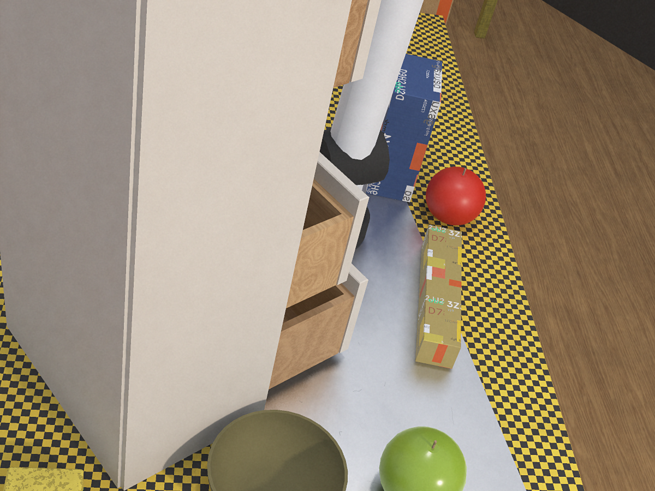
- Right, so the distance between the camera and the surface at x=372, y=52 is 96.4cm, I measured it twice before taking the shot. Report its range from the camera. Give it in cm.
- 96.4cm.
